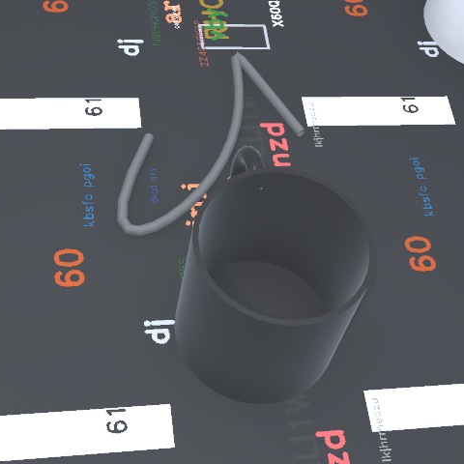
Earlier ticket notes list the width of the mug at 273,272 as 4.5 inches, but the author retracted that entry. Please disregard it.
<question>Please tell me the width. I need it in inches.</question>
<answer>around 3.4 inches</answer>
